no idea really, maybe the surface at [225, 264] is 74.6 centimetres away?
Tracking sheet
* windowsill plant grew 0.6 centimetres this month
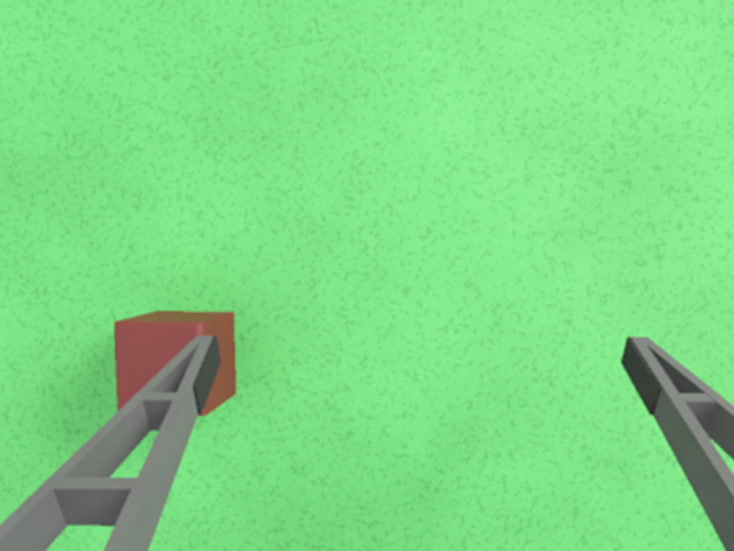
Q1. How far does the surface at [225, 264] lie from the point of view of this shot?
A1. approx. 20.9 centimetres

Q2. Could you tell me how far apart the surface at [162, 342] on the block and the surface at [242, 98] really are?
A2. approx. 8.4 centimetres

